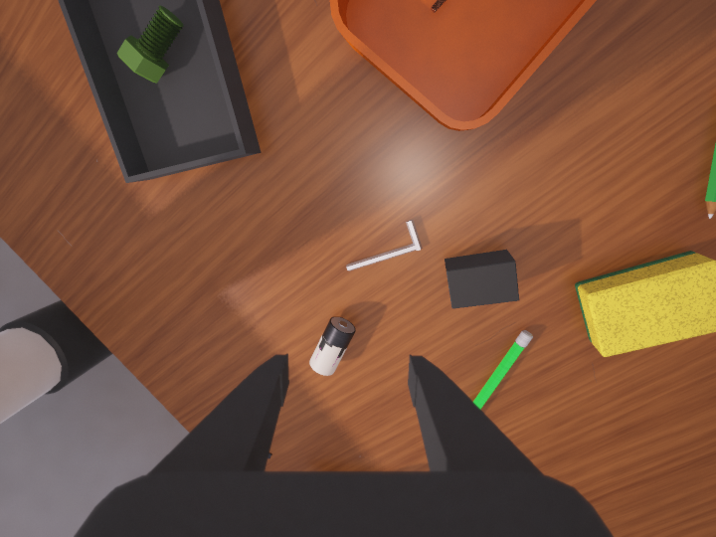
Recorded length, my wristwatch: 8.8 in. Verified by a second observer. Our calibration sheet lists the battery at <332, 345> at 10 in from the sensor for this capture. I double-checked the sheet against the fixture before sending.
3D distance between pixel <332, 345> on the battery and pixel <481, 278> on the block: 4 in.
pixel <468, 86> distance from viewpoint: 8 in.
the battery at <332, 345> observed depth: 10 in.
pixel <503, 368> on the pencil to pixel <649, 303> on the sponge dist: 3 in.
